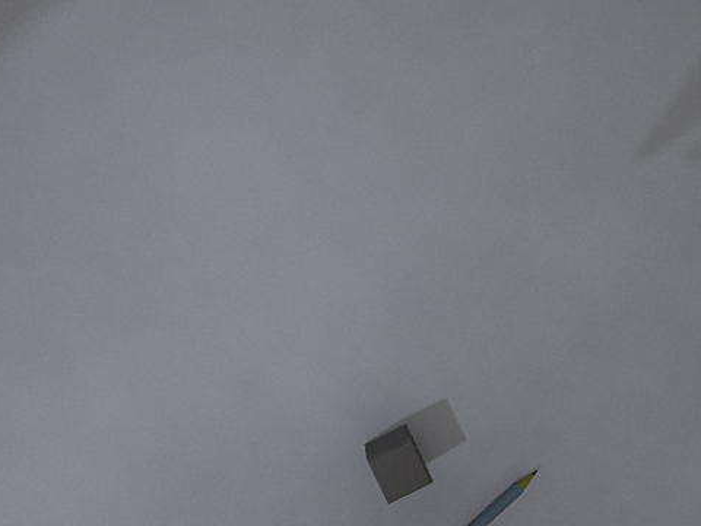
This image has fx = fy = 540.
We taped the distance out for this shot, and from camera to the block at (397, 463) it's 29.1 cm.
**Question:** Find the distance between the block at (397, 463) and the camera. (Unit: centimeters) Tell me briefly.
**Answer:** 29.1 cm.

